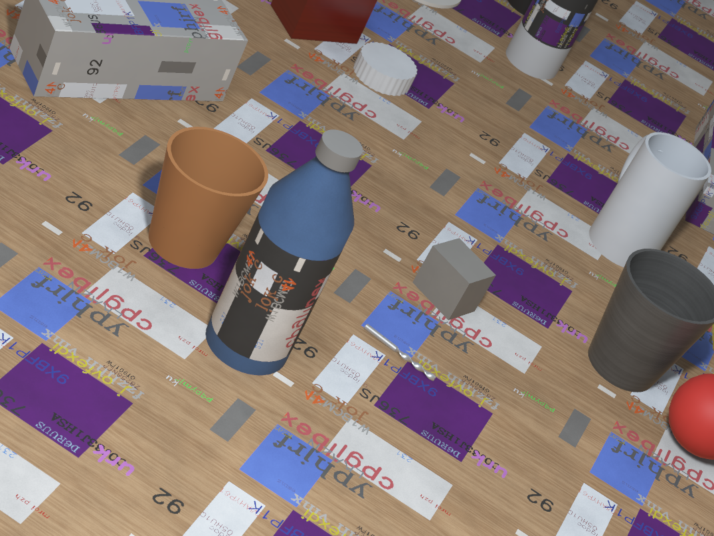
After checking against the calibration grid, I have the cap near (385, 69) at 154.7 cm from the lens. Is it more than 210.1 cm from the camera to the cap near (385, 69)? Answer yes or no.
no
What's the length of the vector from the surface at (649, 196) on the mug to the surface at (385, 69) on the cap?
28.3 cm
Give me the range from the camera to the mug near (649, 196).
144.2 cm from the camera.
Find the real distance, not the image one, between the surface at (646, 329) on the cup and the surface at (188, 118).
I get 42.5 cm.
